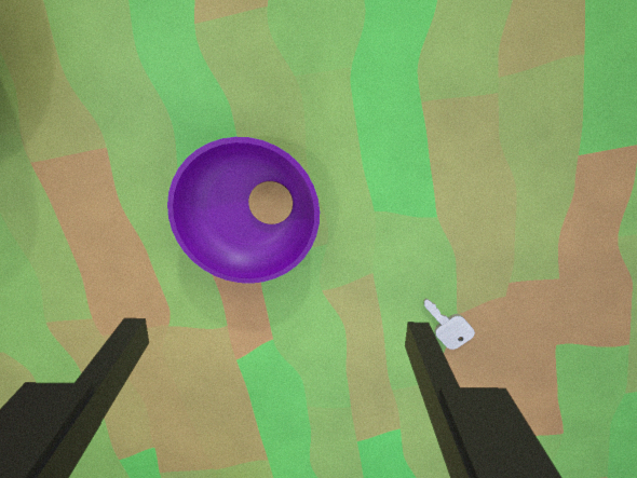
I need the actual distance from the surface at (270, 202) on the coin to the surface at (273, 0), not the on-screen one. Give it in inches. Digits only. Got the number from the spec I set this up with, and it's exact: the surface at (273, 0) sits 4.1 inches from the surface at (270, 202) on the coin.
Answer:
4.1
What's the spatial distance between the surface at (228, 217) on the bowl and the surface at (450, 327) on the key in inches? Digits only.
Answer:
6.3
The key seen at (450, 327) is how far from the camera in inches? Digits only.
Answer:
10.7
